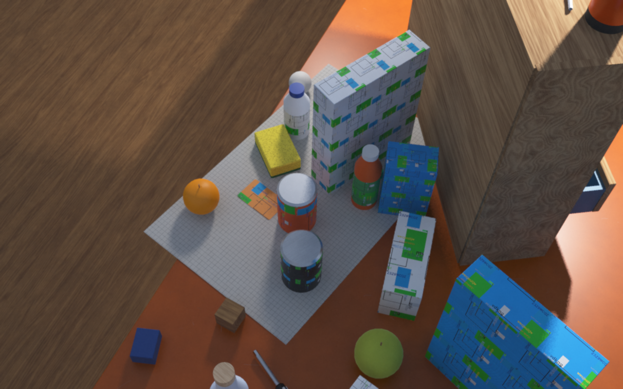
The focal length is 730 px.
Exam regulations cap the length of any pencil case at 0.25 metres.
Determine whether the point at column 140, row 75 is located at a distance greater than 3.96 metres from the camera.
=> Nope.
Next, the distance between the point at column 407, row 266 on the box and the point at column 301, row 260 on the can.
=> 0.18 metres.
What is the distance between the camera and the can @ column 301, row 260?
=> 1.25 metres.
